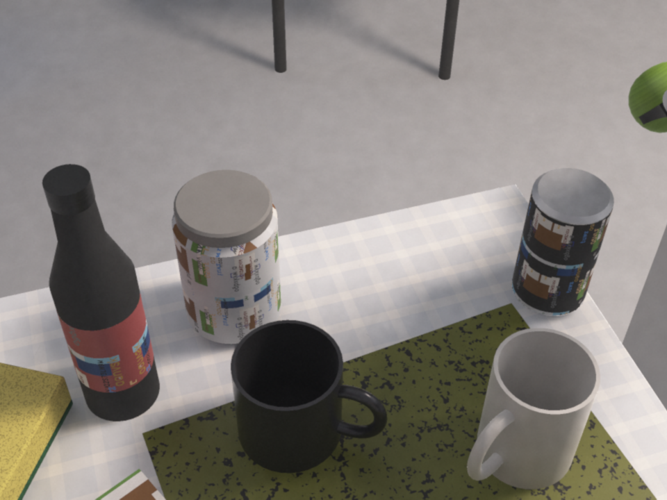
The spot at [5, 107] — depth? roughly 81.8 inches
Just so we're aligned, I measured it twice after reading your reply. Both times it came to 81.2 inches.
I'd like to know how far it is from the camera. 81.2 inches
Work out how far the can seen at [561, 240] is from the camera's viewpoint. roughly 29.5 inches
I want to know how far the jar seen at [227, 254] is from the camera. roughly 28 inches
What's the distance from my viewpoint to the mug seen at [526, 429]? roughly 25.6 inches
